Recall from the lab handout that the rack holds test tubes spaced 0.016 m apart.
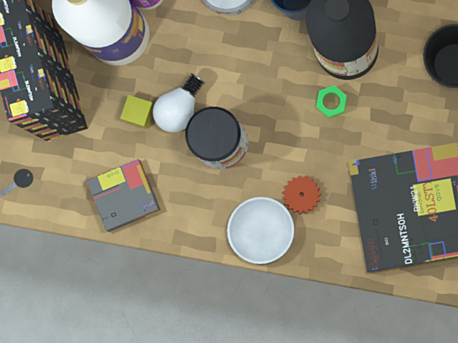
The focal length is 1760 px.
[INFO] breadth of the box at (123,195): 0.08 m
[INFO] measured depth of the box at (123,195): 2.41 m
